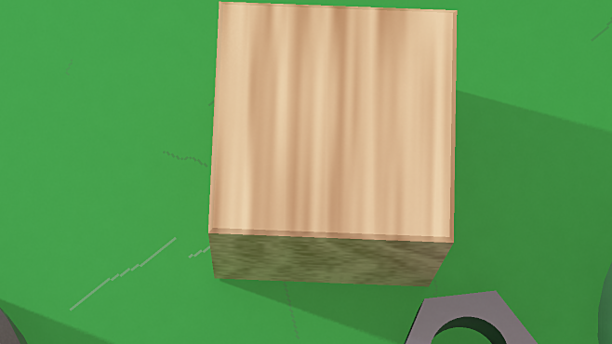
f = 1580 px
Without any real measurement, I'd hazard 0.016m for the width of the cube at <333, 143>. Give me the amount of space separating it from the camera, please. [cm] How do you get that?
Real size ~ 5.7 cm
Endpoints: (213, 139), (454, 149)
Size in the image = sqrt((454 - 213)**2 + (149 - 139)**2) = 241 px
Distance = focal length * real size / size in the image = 1580 * 5.7 / 241 = 37.4 cm
